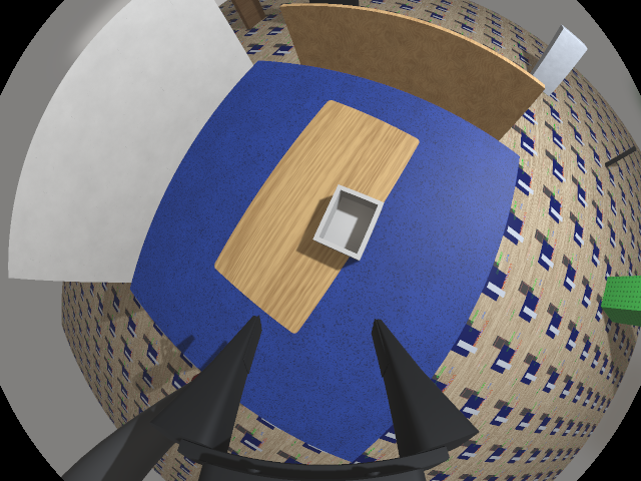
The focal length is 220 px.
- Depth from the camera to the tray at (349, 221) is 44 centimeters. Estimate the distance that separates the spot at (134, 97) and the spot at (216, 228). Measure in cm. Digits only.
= 45.4
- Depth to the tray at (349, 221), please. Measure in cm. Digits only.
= 44
